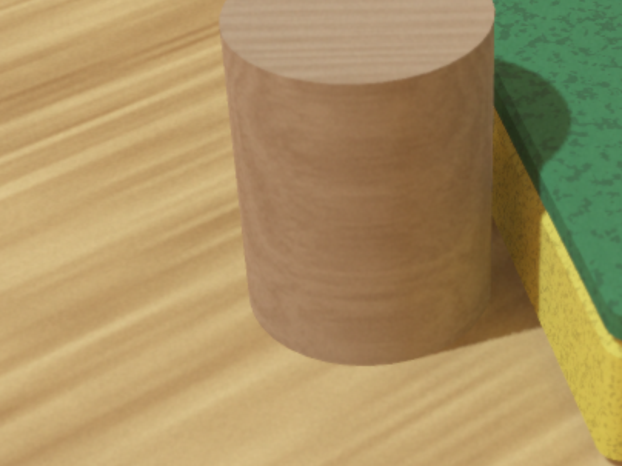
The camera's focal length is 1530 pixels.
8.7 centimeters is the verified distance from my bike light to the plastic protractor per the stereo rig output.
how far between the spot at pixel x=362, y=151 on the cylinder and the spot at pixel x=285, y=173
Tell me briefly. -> About 1.2 centimeters, straight-line.
